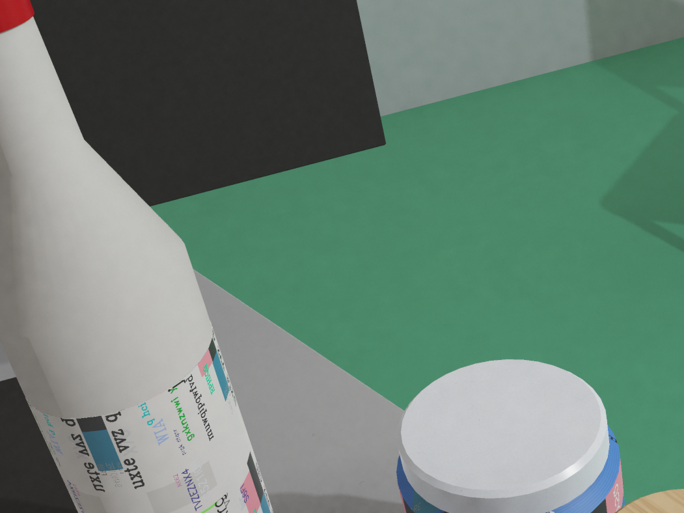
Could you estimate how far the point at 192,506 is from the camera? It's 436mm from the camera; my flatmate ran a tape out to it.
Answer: No need to estimate: it's 436mm.
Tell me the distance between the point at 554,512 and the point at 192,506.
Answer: It comes to 154mm.
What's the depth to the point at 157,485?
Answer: The depth is 425mm.
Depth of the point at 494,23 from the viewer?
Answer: 3273mm from the camera.
